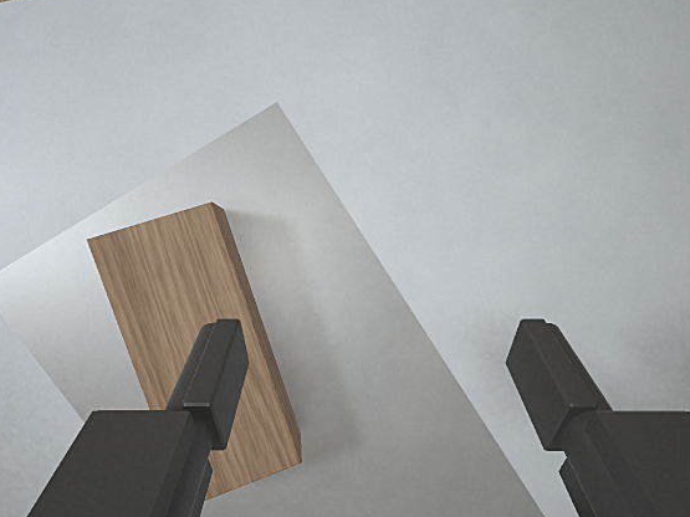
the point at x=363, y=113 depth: 24.2cm
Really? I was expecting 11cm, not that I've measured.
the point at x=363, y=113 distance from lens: 24.2cm
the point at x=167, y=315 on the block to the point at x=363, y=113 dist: 16.7cm
